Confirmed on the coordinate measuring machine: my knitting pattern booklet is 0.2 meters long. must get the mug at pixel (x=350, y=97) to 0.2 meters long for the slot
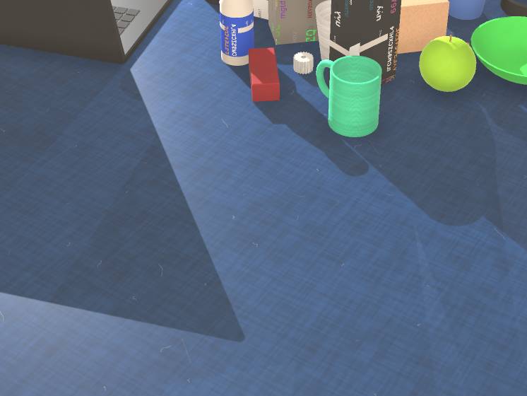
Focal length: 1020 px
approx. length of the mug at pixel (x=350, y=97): 0.1 meters
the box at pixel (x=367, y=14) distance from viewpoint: 1.33 meters
